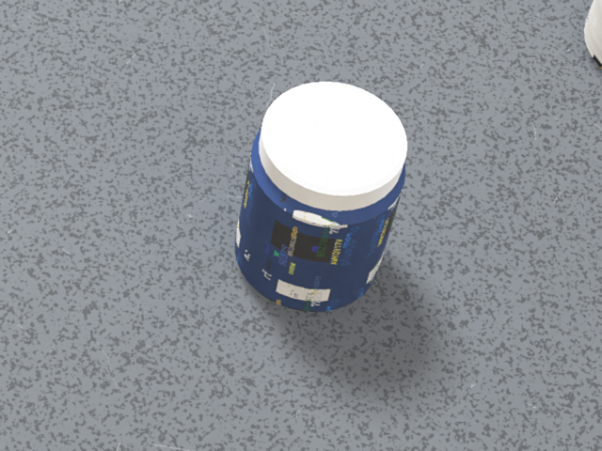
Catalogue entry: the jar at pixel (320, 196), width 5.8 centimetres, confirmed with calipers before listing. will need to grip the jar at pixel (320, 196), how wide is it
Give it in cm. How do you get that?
True size ≈ 5.8 cm (given)
Answer: 5.8 cm
